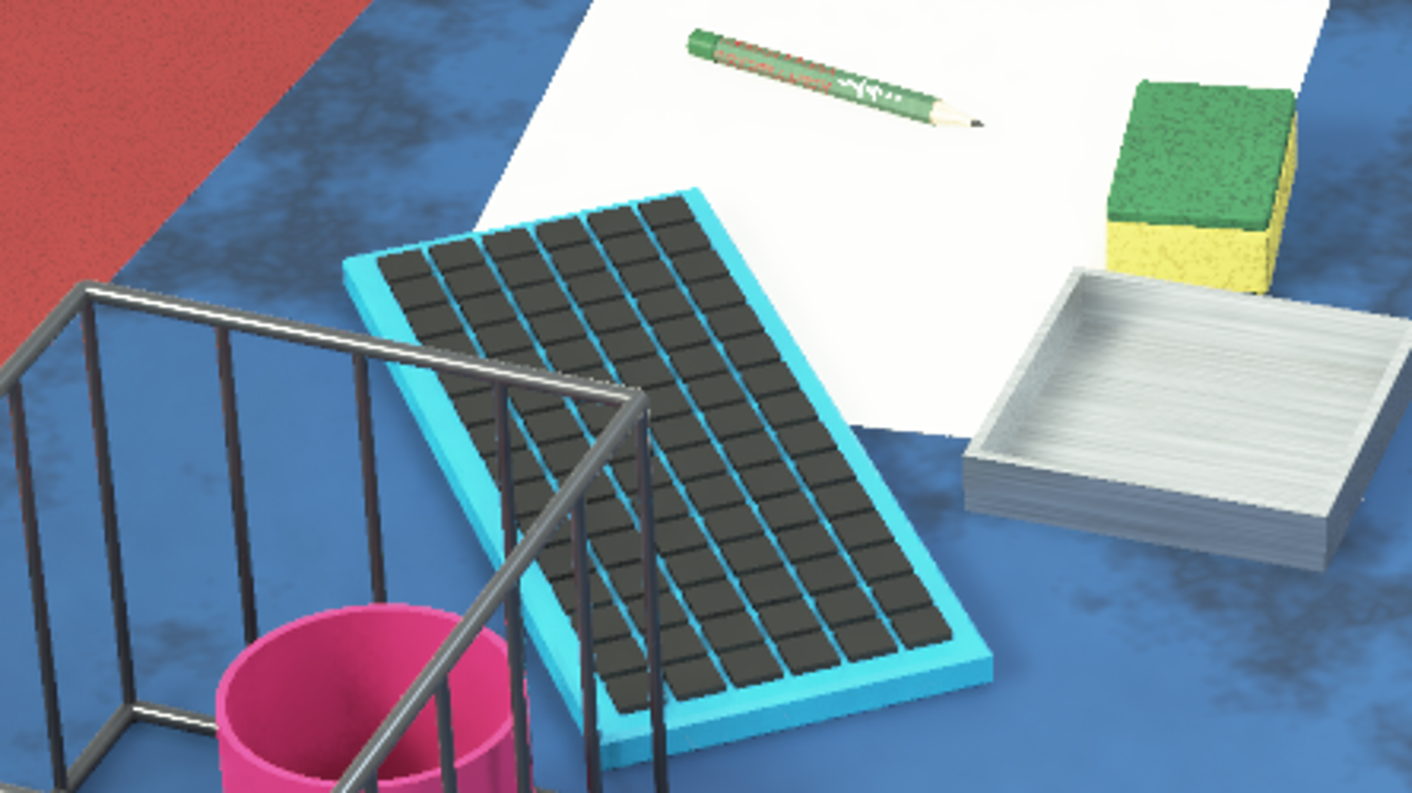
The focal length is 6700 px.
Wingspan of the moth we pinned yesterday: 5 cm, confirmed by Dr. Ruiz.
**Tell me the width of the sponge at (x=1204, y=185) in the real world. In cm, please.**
6

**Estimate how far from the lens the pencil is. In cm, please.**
242

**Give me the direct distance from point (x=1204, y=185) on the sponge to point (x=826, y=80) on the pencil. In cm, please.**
18

